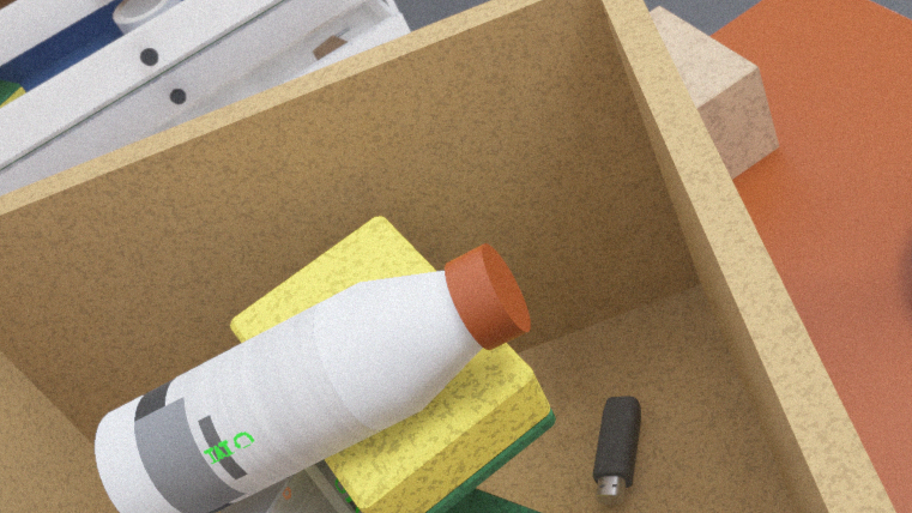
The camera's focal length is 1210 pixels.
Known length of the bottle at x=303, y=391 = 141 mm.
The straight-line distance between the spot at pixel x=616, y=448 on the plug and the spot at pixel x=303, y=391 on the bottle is 160 mm.
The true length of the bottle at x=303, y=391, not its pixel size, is 141 mm.
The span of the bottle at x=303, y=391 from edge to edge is 42 mm.
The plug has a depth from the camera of 477 mm.
